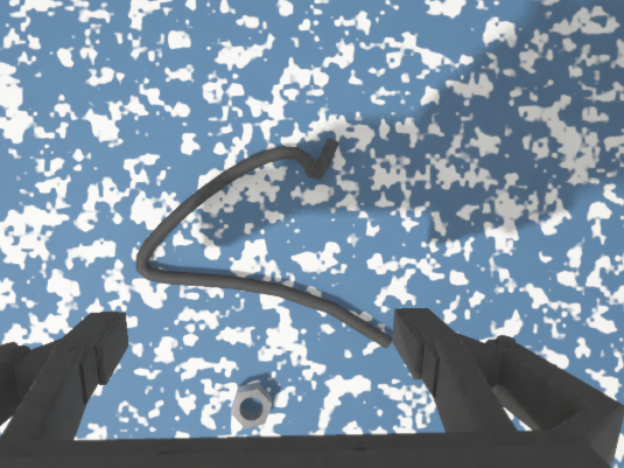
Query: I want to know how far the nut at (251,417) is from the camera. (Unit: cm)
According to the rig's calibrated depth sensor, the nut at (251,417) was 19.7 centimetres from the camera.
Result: 19.7
